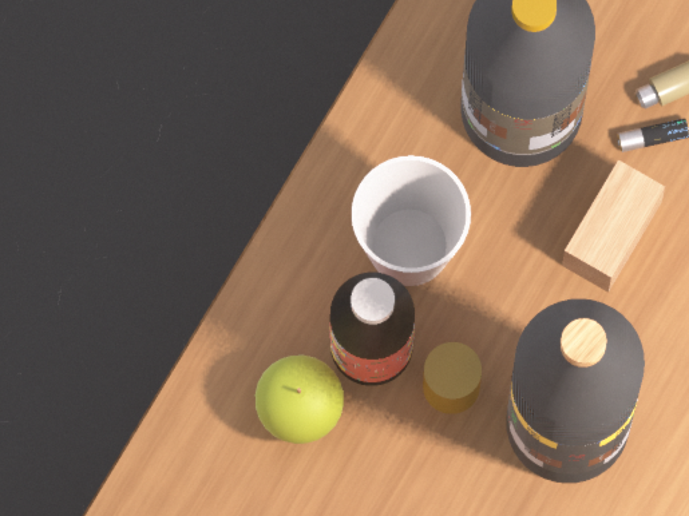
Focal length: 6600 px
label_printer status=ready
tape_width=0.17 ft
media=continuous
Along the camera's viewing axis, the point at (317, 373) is 15.2 ft out.
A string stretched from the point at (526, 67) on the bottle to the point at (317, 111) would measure 3.4 ft.
